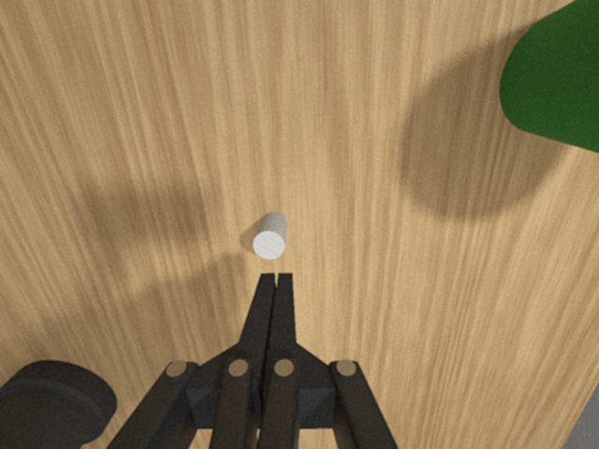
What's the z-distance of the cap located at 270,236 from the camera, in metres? 0.151
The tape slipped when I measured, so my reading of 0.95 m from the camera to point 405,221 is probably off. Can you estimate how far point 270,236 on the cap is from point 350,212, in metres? 0.058
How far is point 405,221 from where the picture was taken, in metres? 0.18
